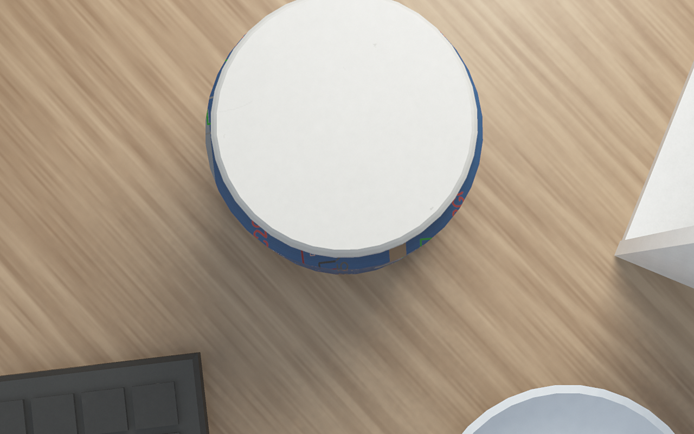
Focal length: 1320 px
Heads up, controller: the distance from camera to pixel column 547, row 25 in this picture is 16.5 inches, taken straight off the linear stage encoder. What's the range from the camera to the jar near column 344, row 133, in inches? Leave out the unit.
12.8

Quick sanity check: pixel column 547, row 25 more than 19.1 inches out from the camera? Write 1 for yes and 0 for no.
0

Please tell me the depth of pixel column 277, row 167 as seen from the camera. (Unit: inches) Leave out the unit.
12.7

